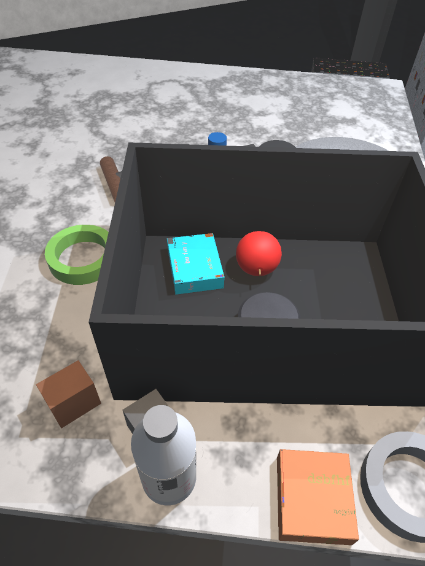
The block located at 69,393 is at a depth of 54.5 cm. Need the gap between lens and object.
The camera is 54.5 cm from the block located at 69,393.
